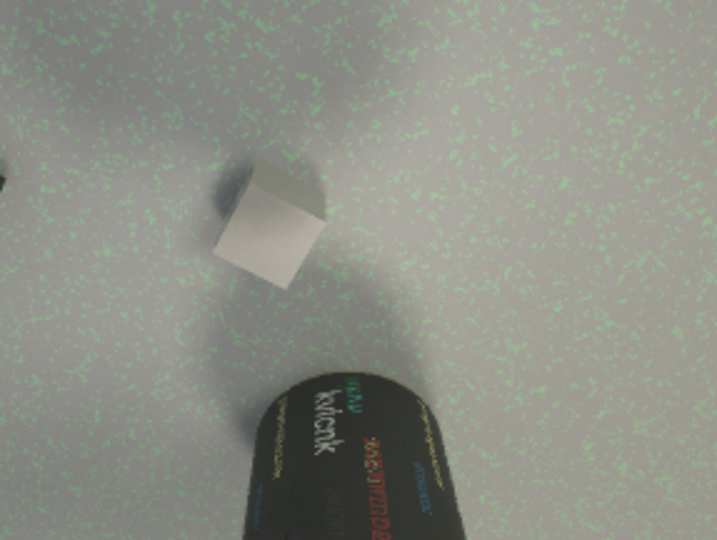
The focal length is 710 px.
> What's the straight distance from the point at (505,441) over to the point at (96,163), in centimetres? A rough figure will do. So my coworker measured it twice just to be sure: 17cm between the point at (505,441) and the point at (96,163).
17
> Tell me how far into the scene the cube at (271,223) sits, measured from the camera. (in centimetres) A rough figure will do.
19
